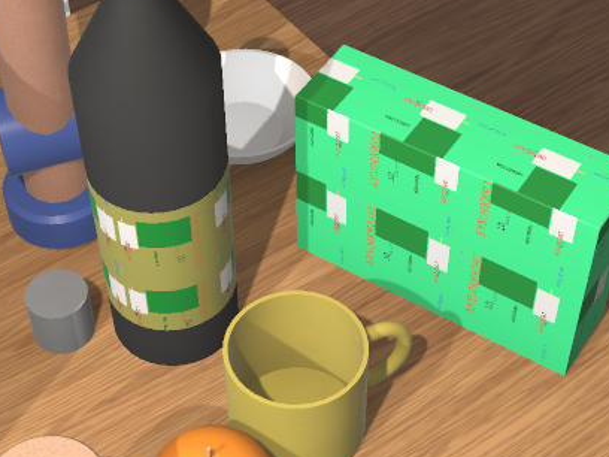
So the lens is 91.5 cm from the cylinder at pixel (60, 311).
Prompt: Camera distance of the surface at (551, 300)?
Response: That's 88.2 cm.

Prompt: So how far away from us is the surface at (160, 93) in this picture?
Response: Depth: 75.6 cm.

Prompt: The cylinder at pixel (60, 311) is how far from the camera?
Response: I'll go with the given 91.5 cm.

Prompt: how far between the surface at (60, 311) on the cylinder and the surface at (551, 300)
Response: 32.2 cm

